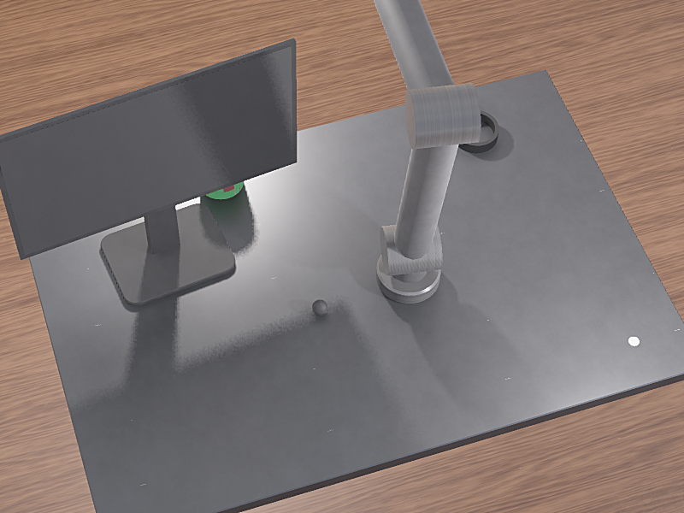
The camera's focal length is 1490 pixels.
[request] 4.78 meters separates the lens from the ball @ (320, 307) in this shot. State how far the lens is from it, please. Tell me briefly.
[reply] Depth: 4.78 meters.
